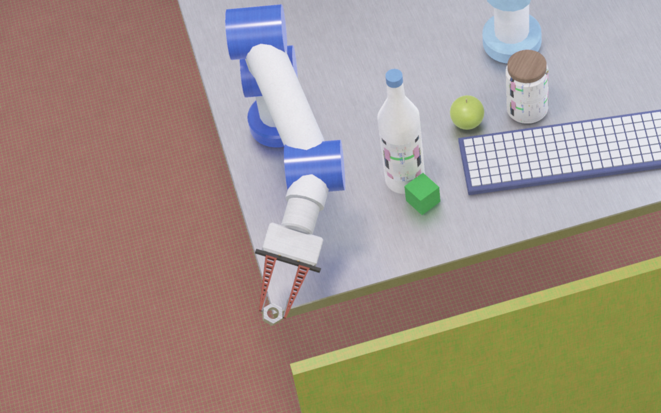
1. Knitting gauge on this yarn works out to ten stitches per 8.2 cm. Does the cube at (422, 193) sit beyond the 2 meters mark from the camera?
yes
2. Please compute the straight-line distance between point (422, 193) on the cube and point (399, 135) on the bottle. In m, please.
about 0.14 meters
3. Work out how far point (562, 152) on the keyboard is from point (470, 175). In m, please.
about 0.18 meters
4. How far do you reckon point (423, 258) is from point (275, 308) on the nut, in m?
about 0.34 meters
